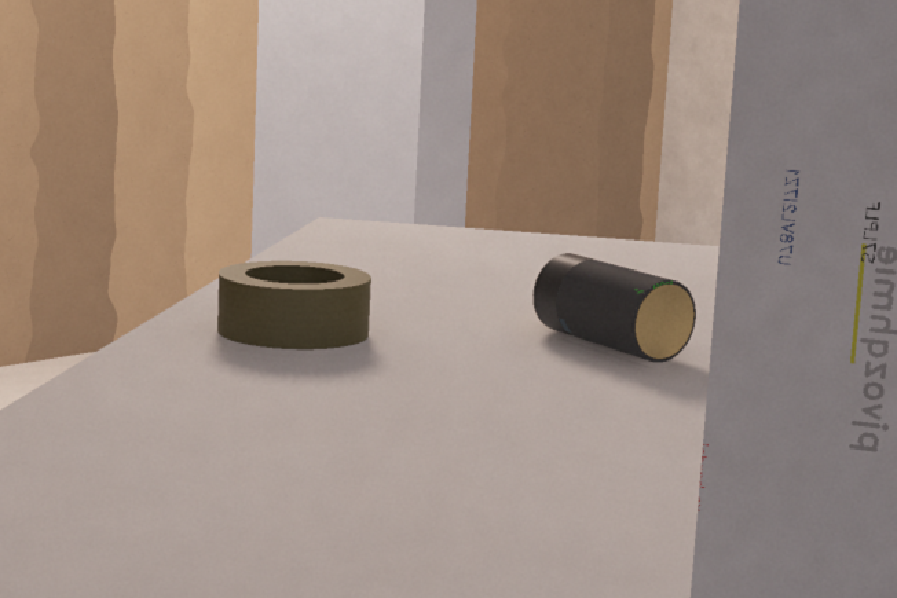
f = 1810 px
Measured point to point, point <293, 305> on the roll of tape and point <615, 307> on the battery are 9.9 centimetres apart.
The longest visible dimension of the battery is 5.5 centimetres.
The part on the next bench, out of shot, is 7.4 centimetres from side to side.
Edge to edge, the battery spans 2.5 centimetres.
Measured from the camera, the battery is 55.7 centimetres away.
